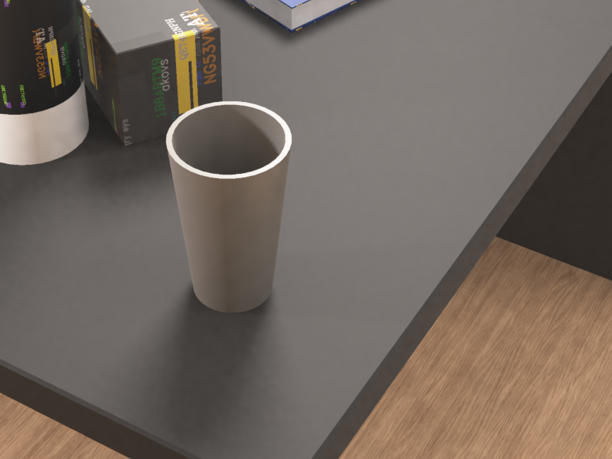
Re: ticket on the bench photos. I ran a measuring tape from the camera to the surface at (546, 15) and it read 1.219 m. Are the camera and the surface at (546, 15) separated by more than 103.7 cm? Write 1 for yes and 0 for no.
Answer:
1
